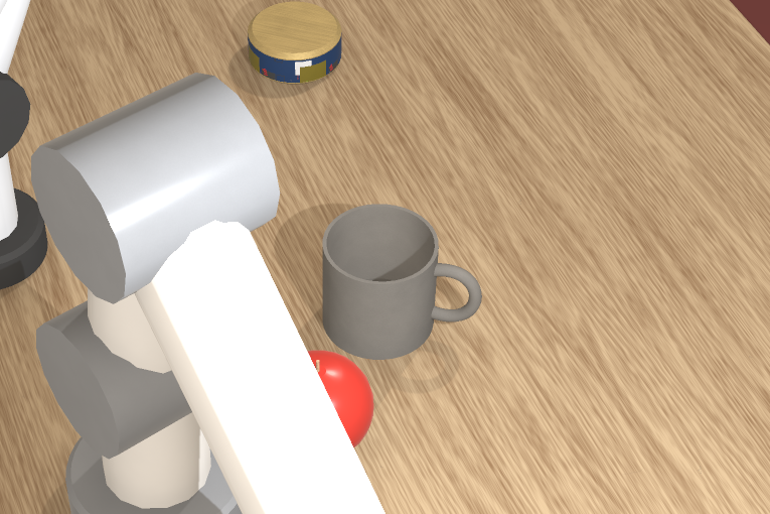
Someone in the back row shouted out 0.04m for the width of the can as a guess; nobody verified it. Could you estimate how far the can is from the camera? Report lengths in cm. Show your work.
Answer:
Actual size ≈ 8.3 cm
Opposite edges: (248, 42), (340, 42)
Size in pixels = 340 - 248 = 92 px
Focal length ≈ 1760 px
Depth = focal length · actual size / size in pixels = 1760 · 8.3 / 92 = 158.8 cm
